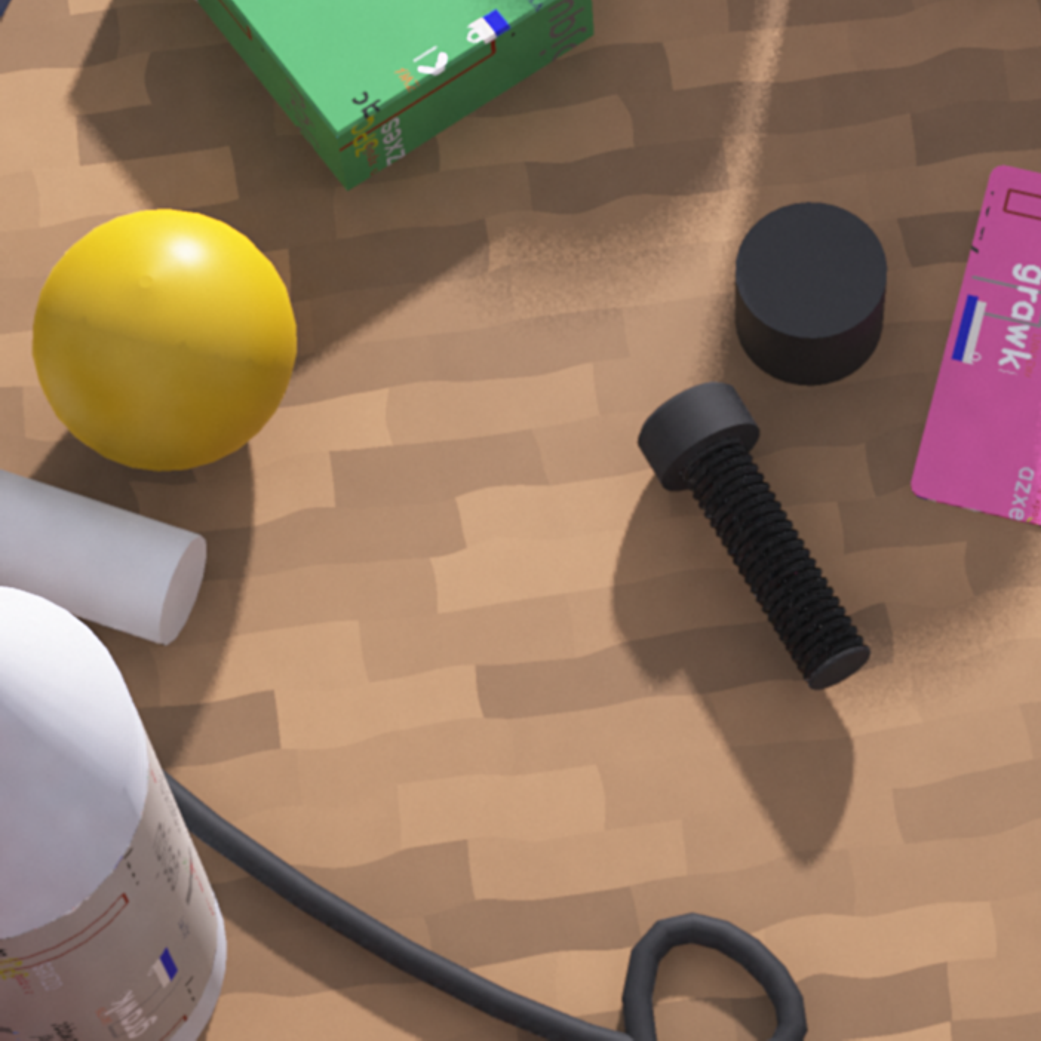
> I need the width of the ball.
~5.6 cm
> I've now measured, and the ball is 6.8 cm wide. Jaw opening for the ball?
6.8 cm
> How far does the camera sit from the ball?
~94.7 cm
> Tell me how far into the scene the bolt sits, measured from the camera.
~97.4 cm
